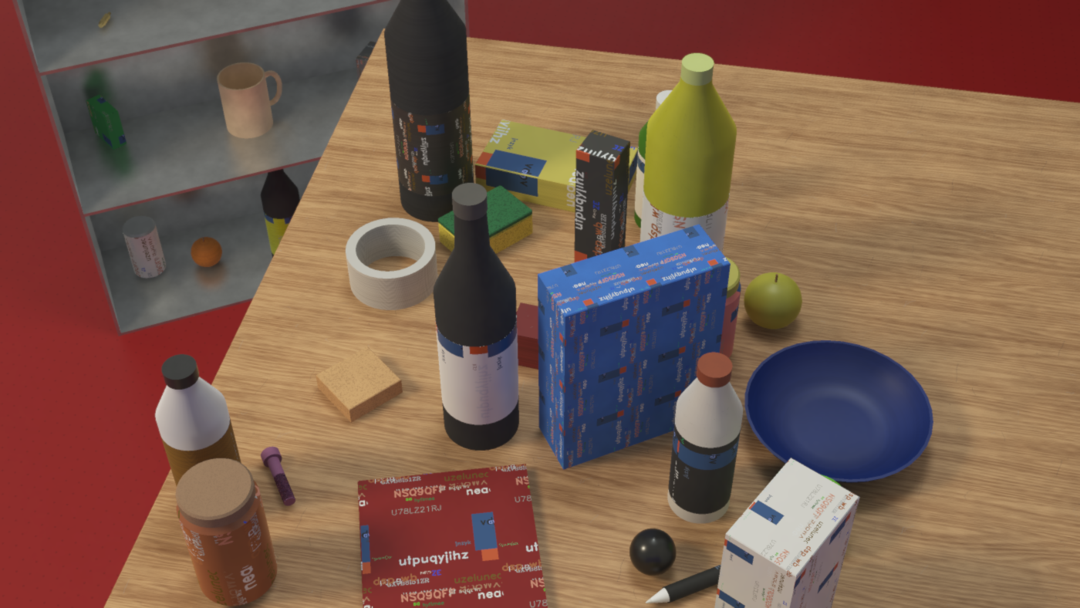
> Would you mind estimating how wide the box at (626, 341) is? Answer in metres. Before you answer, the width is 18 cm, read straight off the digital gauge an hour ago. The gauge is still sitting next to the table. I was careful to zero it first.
0.18 meters
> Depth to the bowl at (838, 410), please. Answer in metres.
1.4 meters
